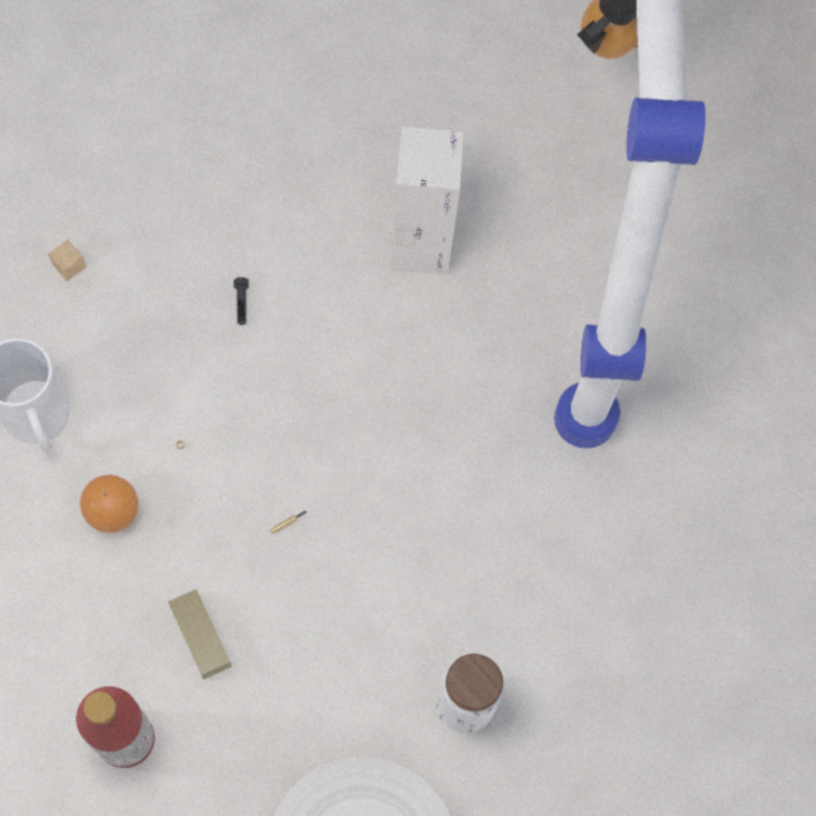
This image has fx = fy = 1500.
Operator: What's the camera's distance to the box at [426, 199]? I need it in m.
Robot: 1.62 m.
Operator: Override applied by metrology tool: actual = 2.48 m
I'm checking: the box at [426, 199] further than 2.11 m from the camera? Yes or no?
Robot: Yes.
